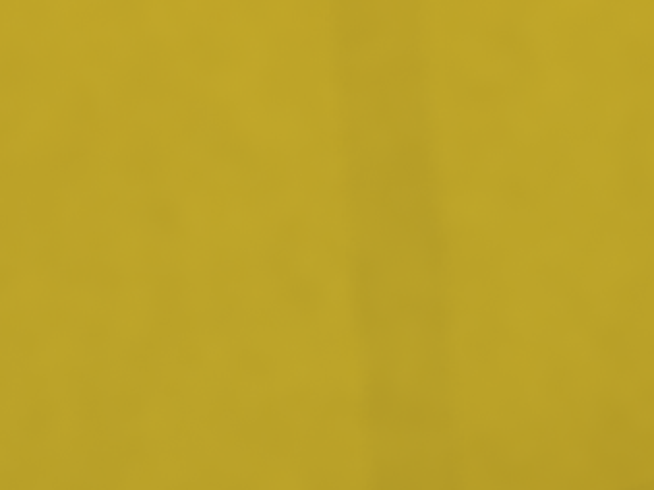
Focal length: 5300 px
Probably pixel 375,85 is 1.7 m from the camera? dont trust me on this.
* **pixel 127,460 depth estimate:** 1.35 m
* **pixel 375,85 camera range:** 1.36 m
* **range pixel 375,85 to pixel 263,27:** 0.04 m
